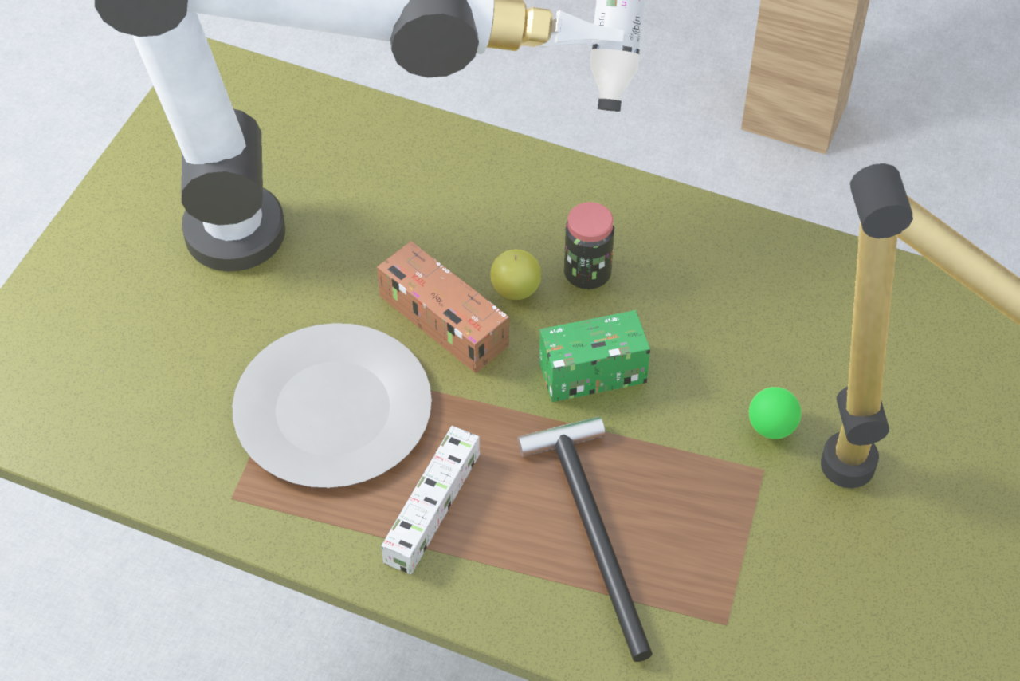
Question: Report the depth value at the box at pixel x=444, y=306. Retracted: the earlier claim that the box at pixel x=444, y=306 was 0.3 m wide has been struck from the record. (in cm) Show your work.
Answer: True span ≈ 8.6 cm
Opposite edges: (423, 330), (462, 281)
Span in the image = √((462 − 423)² + (330 − 281)²) = 63 px
Focal length ≈ 1740 px
Distance = focal length × true span ÷ span in the image = 1740 × 8.6 ÷ 63 = 237.5 cm
